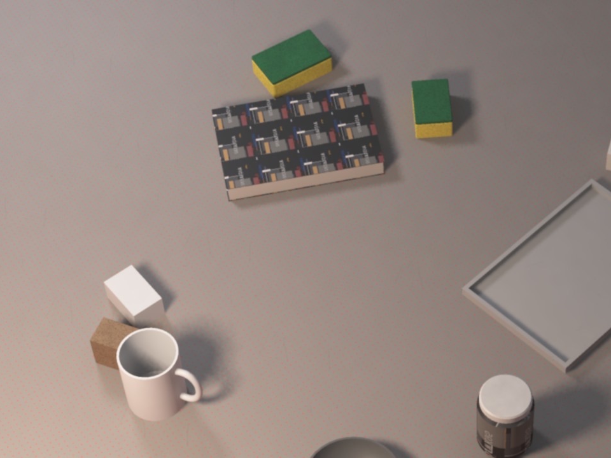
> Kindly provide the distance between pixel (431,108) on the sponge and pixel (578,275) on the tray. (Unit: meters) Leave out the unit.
0.38
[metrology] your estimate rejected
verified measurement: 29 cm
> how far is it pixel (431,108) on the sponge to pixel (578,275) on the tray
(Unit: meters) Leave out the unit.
0.29
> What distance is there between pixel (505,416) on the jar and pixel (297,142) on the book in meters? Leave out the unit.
0.5
